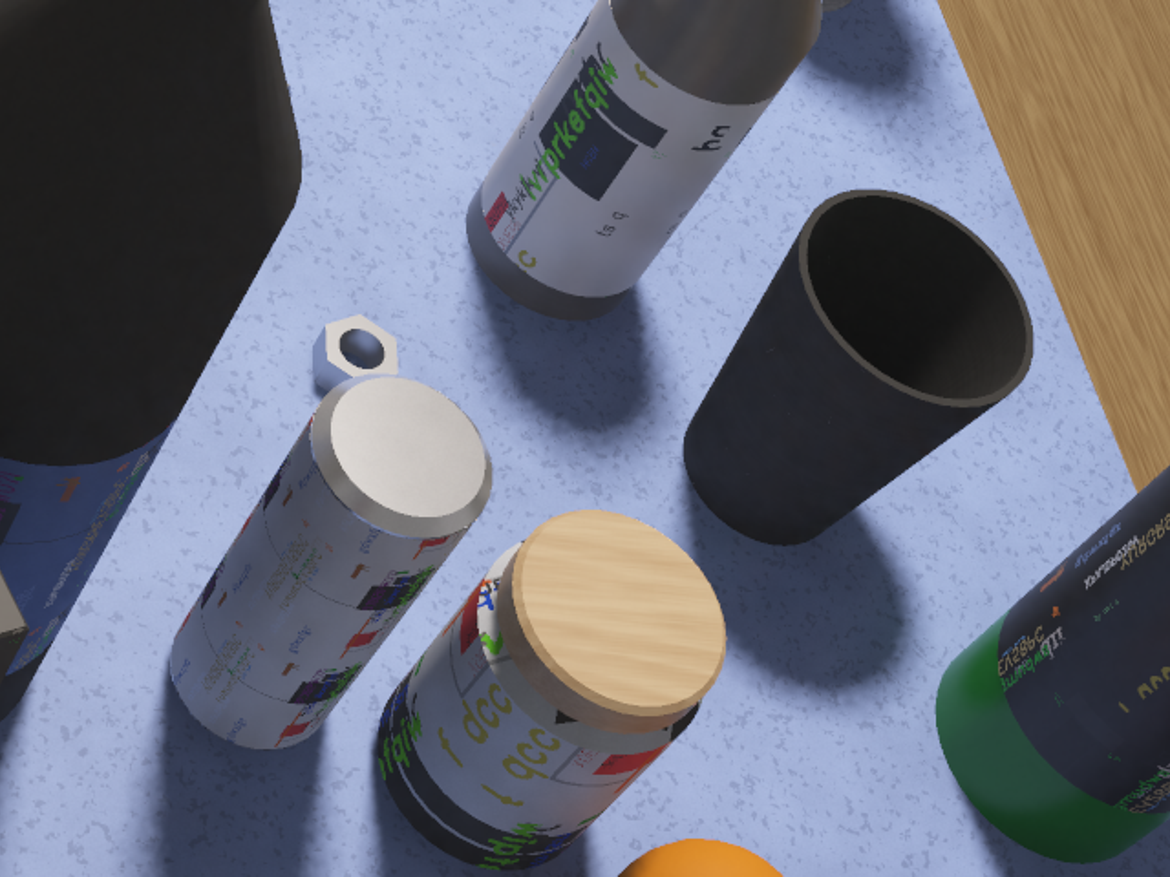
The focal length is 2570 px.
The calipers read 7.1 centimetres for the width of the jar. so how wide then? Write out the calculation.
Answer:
Physical span ~ 7.1 cm (given)
So the width is 7.1 cm.
